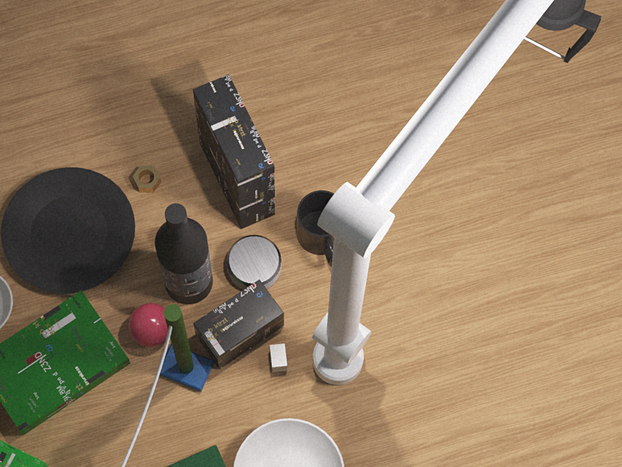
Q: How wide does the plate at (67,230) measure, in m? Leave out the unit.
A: 0.21
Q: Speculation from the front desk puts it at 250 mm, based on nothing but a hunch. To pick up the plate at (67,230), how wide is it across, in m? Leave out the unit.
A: 0.21
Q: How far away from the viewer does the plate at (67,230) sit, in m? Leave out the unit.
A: 2.23
